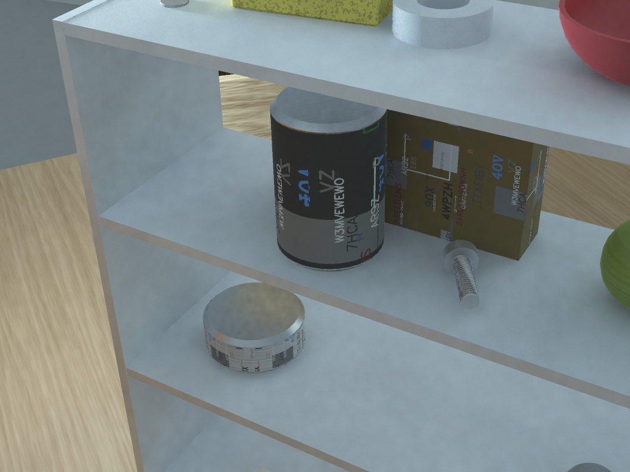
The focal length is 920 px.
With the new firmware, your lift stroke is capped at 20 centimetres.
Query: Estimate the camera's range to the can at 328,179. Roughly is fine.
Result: 57 centimetres
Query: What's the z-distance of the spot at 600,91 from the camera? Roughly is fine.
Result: 49 centimetres
